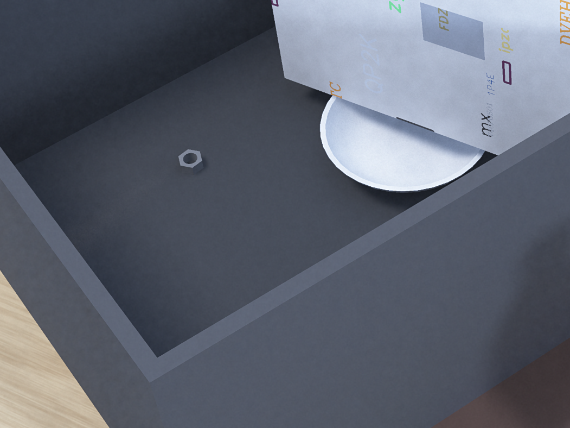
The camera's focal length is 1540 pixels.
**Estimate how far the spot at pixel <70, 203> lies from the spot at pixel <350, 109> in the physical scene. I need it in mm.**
172 mm

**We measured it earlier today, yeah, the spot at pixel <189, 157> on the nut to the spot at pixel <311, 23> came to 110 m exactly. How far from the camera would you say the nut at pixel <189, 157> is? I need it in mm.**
904 mm from the camera.

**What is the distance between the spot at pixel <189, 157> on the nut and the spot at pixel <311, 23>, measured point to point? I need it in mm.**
I think there's been a mix-up: it looks like 110 mm, not 110 m.

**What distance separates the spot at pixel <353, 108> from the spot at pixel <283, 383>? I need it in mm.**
Roughly 273 mm.

